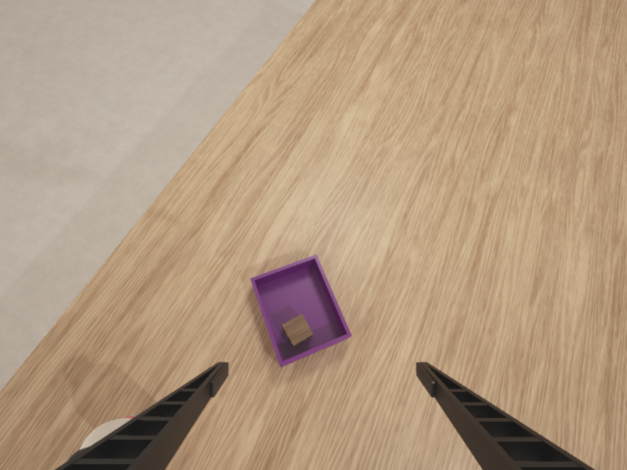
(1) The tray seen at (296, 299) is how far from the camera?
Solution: 0.477 metres
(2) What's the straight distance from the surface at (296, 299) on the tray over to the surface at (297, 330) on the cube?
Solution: 0.057 metres
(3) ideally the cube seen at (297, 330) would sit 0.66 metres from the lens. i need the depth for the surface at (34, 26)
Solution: 1.961 metres
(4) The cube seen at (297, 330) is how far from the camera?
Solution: 0.43 metres
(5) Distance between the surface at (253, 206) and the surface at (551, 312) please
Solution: 0.488 metres
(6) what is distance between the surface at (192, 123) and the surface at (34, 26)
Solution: 1.237 metres
